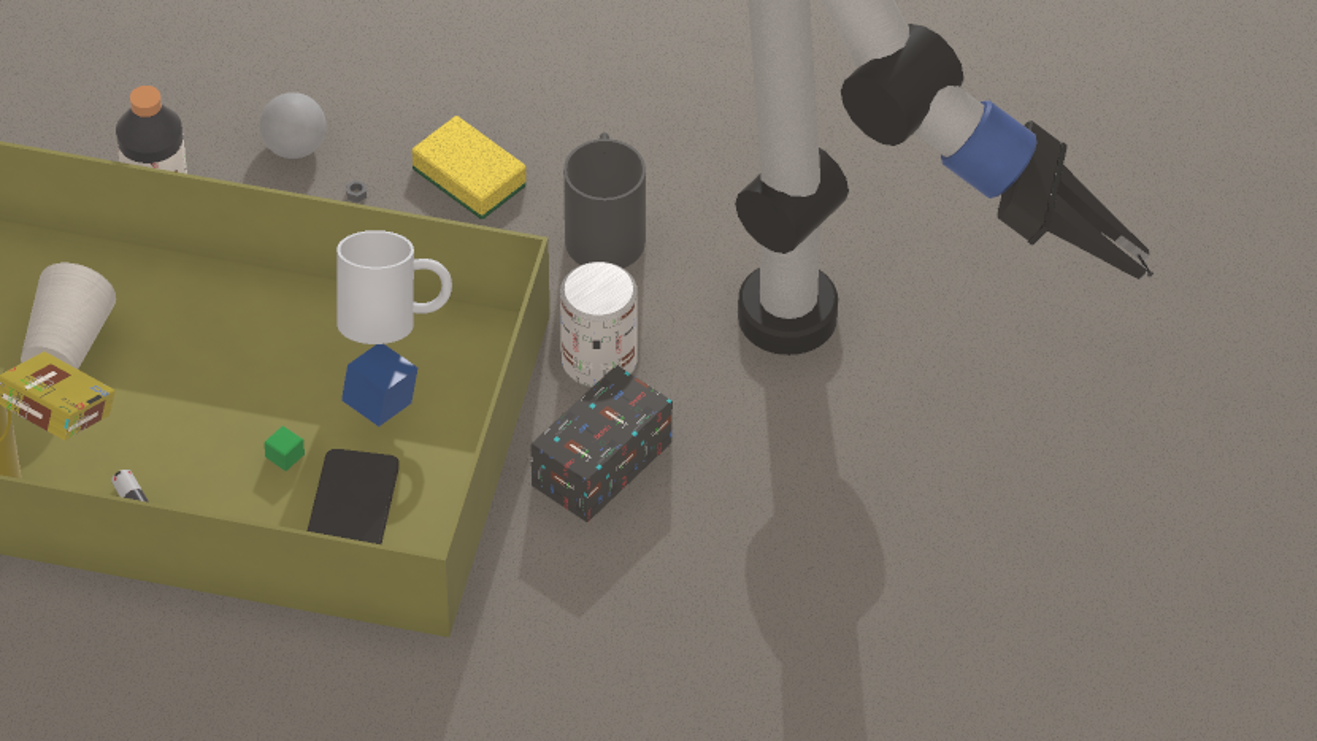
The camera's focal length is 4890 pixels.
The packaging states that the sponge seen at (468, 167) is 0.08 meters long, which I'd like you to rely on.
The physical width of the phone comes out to 0.05 meters.
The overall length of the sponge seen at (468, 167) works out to 0.08 meters.
